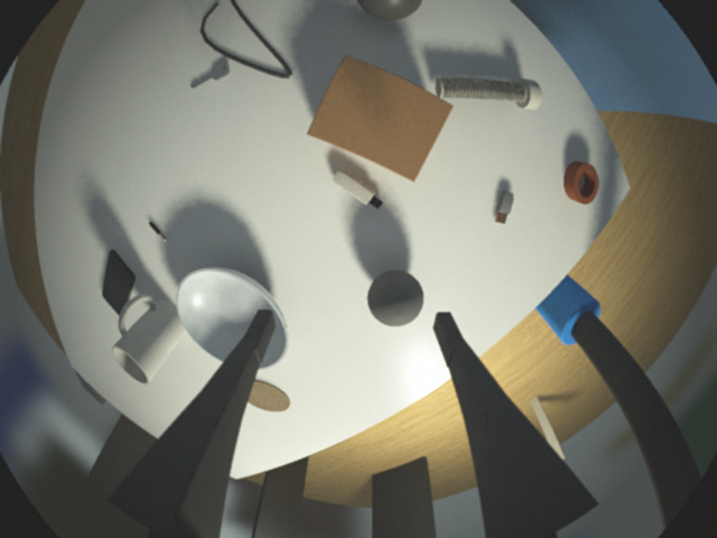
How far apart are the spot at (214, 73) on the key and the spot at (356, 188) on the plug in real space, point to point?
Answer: 19.4 cm
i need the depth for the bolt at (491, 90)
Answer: 15.6 cm
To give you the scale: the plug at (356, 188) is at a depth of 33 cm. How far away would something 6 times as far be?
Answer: 198 cm
